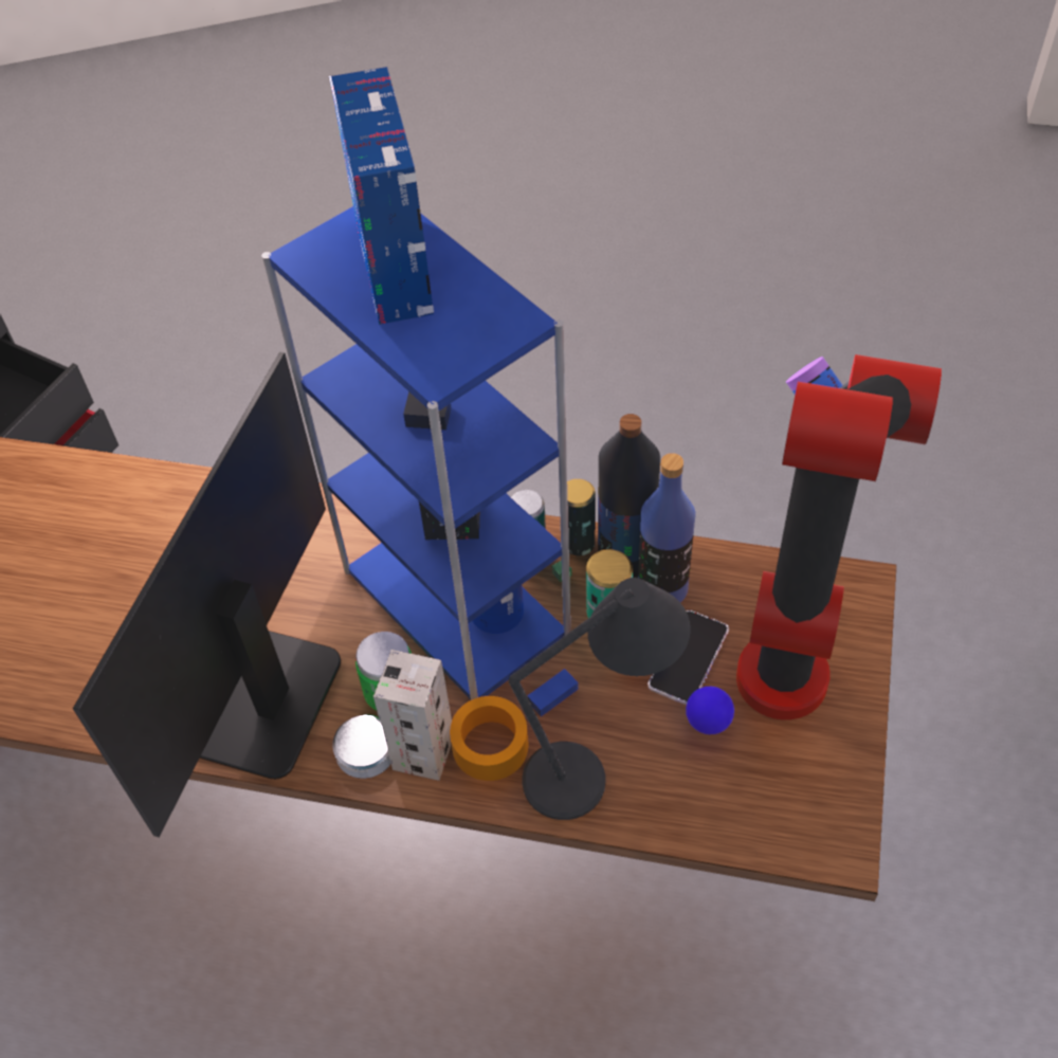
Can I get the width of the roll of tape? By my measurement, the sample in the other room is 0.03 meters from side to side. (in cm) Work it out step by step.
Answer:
Depth ≈ 186.9 cm
Opposite edges: (451, 738), (527, 738)
Size in the image = 527 − 451 = 76 px
Focal length ≈ 1360 px
Physical size = depth × size in the image ÷ focal length = 186.9 × 76 ÷ 1360 = 10.4 cm
